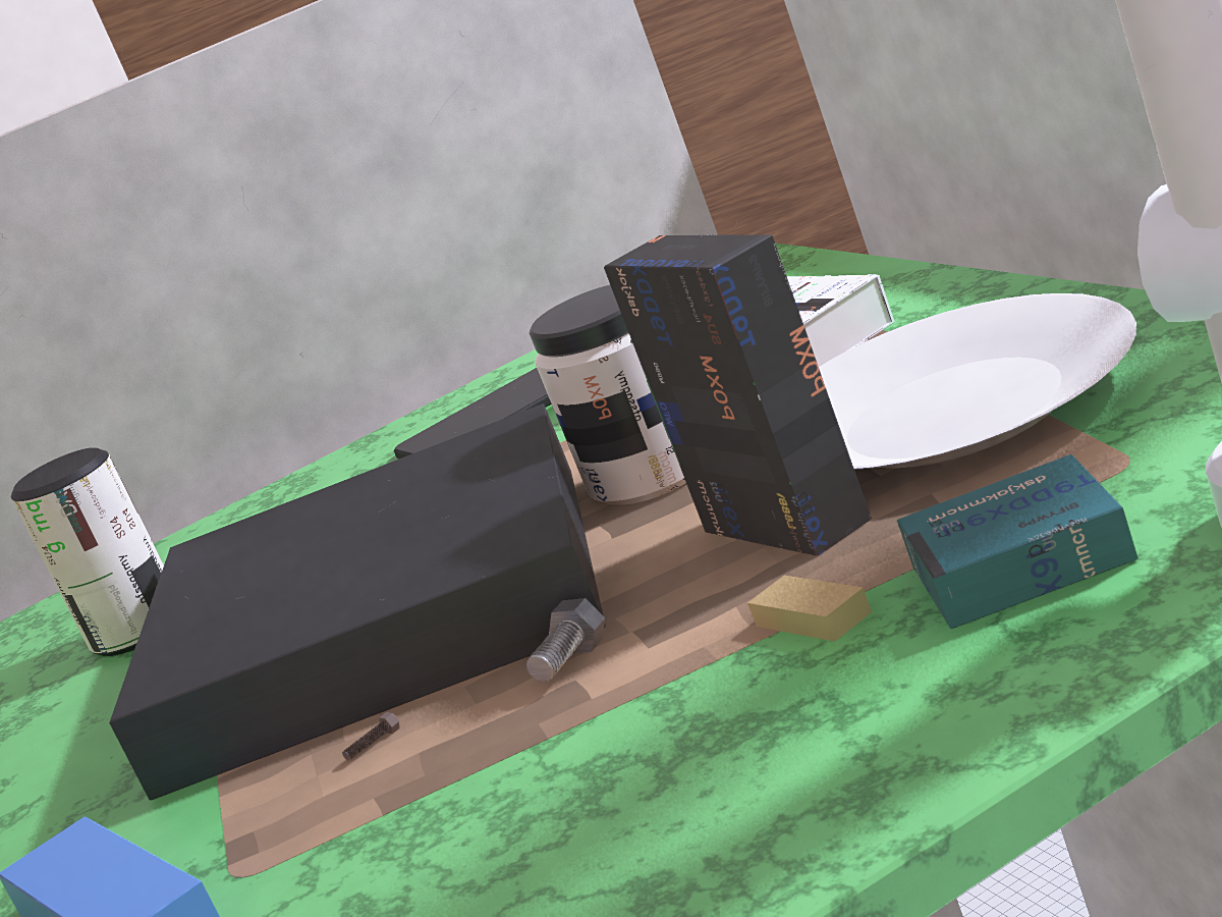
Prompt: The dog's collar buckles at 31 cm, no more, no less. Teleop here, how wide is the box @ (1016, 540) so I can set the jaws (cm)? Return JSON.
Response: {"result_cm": 9.5}

